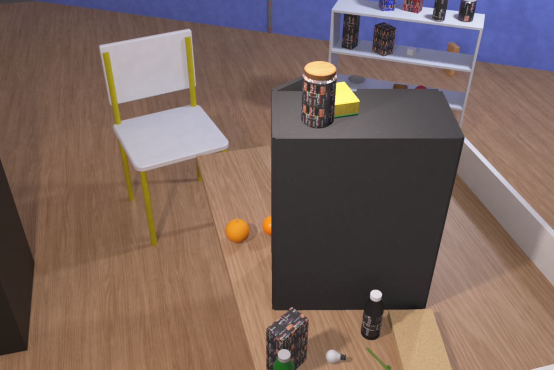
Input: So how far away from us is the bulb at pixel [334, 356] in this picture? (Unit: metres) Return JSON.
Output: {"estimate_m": 1.6}
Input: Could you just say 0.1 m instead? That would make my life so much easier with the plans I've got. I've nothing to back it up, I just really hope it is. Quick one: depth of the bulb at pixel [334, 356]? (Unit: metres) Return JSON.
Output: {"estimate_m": 1.6}
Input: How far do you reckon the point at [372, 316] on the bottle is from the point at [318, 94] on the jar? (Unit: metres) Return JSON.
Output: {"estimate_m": 0.6}
